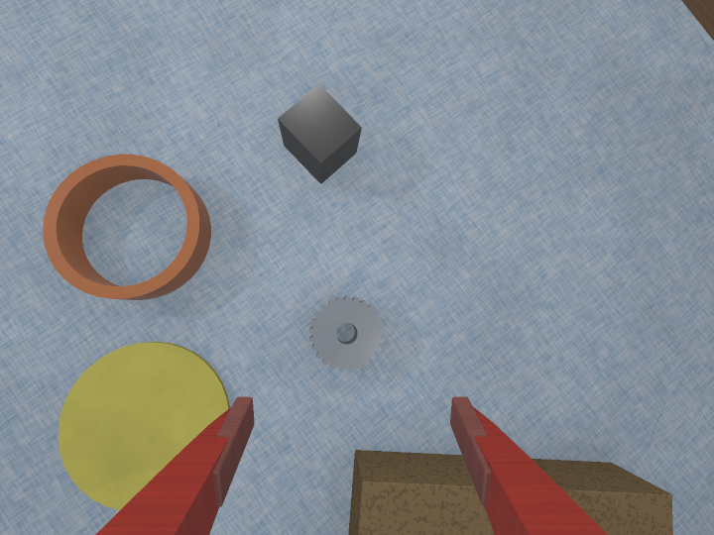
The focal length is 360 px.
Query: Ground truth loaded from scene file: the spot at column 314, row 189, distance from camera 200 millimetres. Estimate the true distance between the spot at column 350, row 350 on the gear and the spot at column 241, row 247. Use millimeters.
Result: 79 millimetres
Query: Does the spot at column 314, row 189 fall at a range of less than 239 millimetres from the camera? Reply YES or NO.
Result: YES
